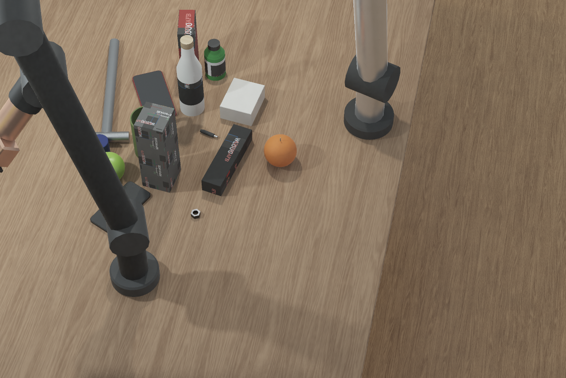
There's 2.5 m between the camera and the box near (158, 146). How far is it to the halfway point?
1.25 m

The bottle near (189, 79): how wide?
0.06 m

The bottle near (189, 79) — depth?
2.67 m

